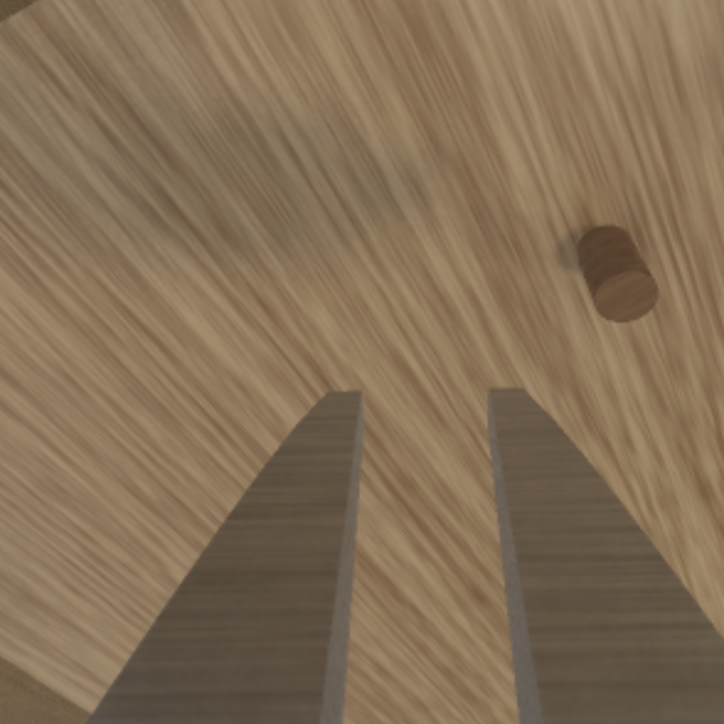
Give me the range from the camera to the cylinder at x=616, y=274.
about 18.7 centimeters
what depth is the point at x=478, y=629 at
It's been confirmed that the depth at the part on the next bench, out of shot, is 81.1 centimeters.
about 37.8 centimeters
